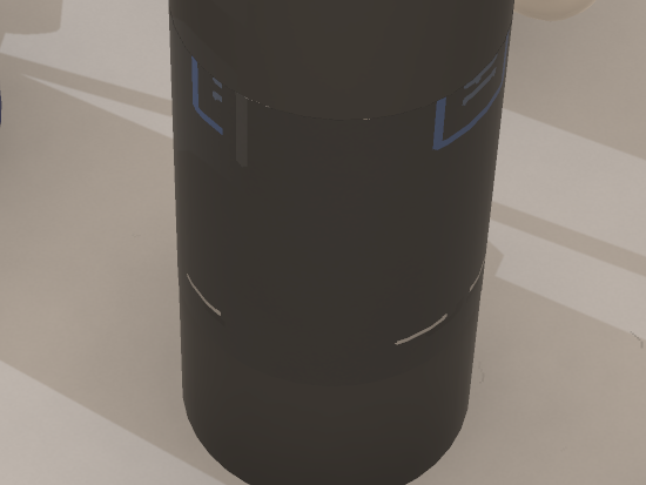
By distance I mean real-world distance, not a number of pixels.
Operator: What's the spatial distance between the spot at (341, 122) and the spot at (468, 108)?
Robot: about 2.5 cm
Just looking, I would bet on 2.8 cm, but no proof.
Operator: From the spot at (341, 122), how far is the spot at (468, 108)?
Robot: about 2.5 cm
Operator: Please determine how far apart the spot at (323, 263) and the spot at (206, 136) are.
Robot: about 3.2 cm
